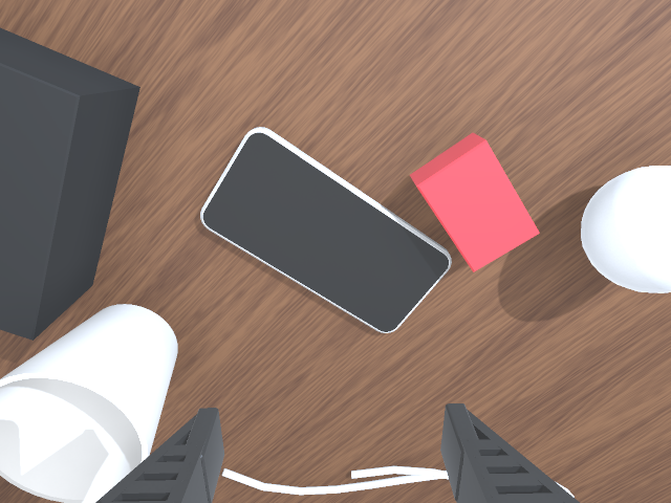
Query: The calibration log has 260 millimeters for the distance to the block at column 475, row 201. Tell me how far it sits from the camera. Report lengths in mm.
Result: 260 millimeters
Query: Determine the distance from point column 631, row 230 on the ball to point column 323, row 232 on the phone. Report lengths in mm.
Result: about 171 millimeters
